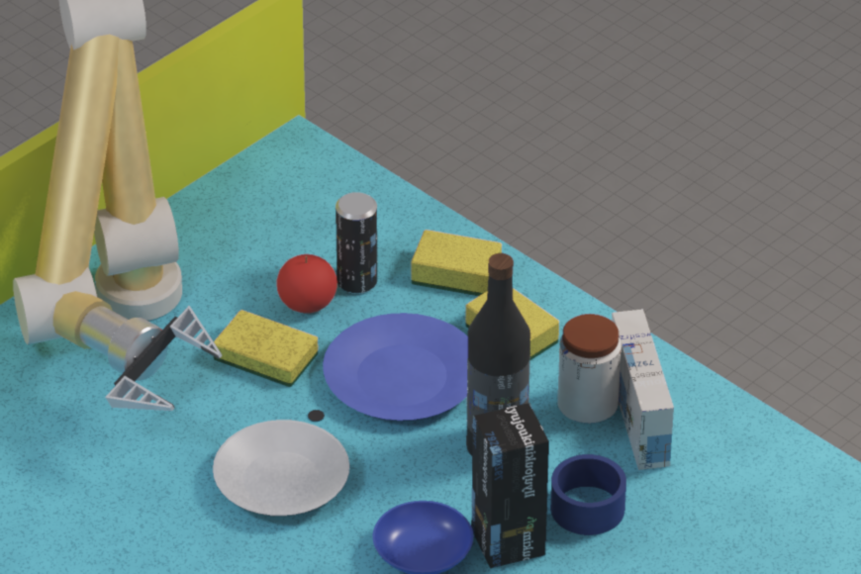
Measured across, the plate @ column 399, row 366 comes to 0.6 feet.
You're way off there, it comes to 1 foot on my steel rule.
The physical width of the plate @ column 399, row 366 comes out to 1 foot.
